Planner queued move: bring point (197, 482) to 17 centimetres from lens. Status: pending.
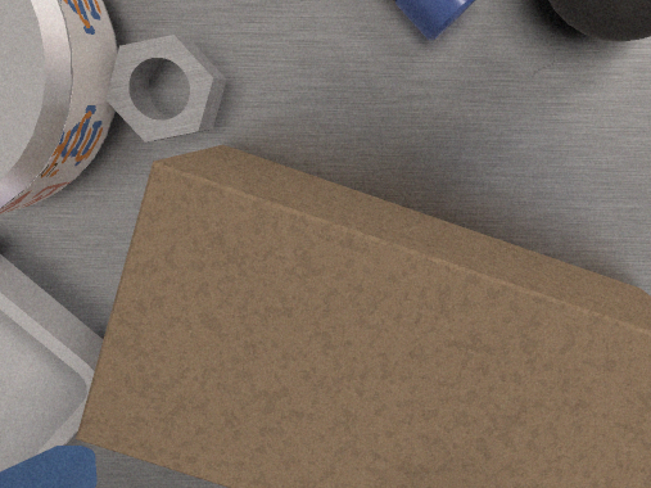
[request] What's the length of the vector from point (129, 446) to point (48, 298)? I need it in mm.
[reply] 72
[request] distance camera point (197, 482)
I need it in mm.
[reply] 218
